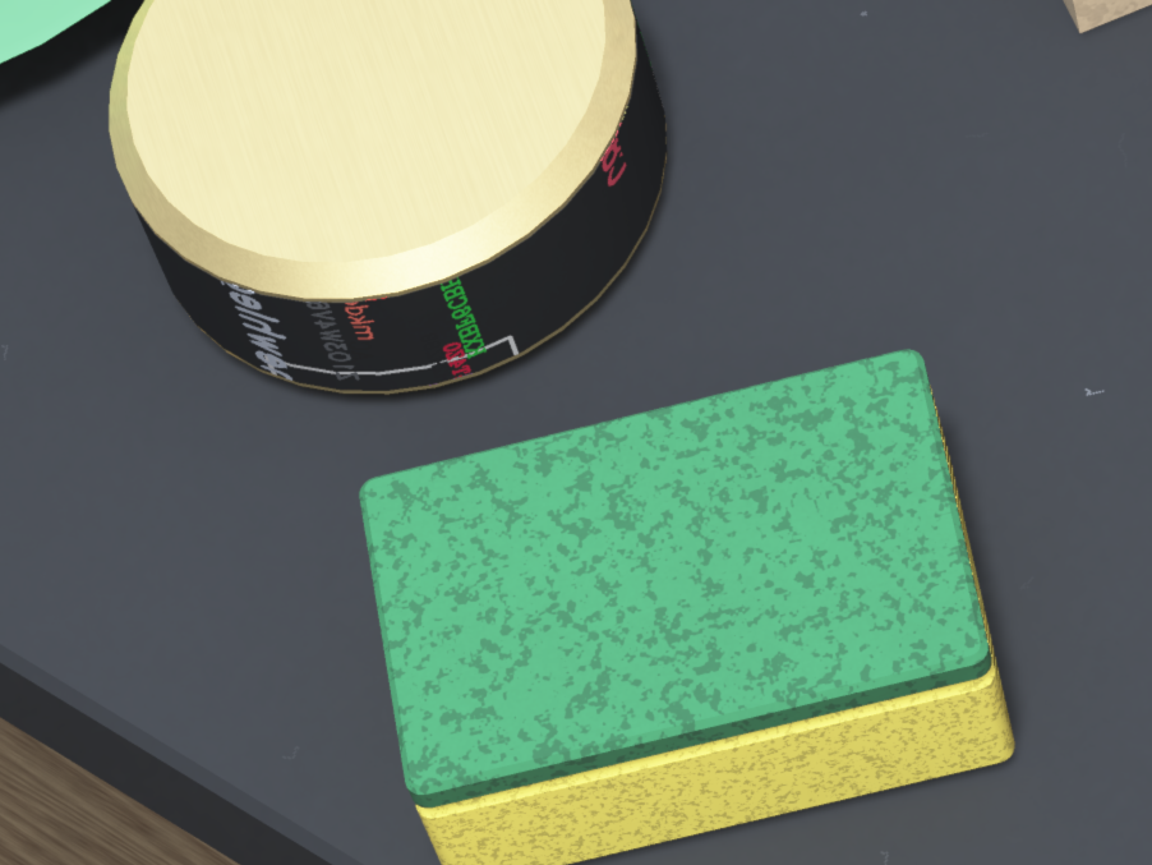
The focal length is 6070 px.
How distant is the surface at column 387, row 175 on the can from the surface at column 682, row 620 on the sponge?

9.5 centimeters

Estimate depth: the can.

93.9 centimeters

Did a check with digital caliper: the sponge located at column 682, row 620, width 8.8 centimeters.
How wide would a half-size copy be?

4.4 centimeters

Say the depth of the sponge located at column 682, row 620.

89.2 centimeters

